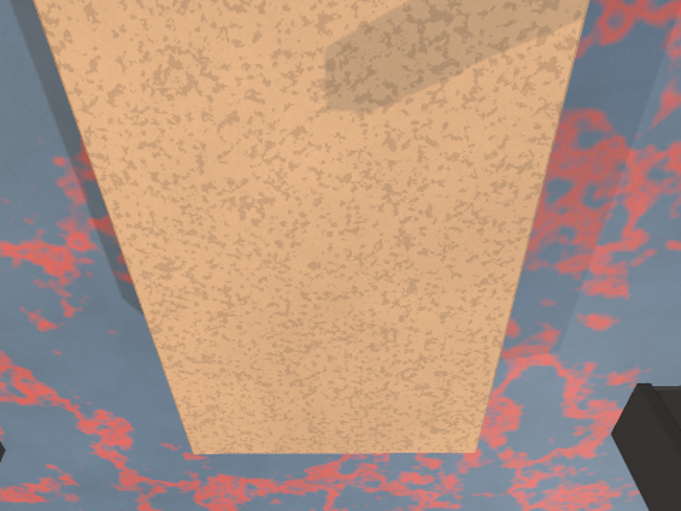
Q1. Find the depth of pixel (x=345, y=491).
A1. 32.6 cm

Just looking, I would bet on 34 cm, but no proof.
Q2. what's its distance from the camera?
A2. 32.6 cm

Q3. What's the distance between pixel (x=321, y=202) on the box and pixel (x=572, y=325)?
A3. 14 cm

